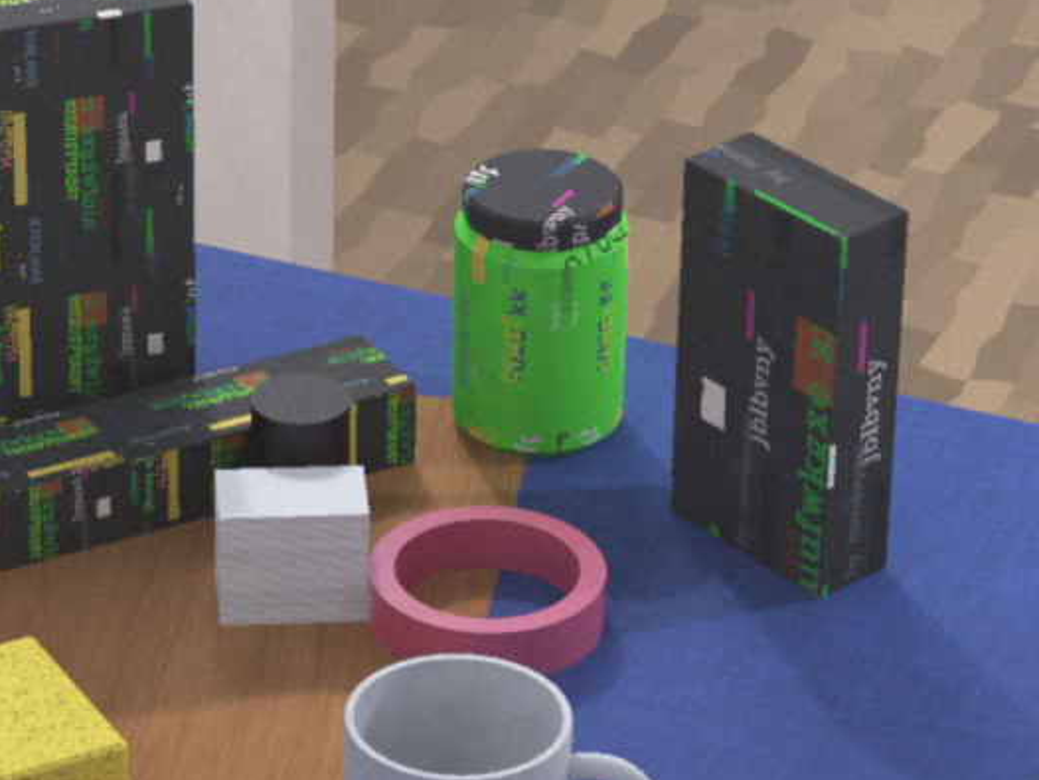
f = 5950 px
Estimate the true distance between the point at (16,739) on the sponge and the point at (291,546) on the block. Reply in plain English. I'd say 0.17 meters.
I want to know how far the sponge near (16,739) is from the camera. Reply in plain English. 2.31 meters from the camera.
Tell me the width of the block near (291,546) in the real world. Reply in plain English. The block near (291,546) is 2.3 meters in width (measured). I think there's been a mix-up: it looks like 0.06 meters, not 2.3 meters.
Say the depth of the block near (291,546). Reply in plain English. It's roughly 2.41 meters from the lens.
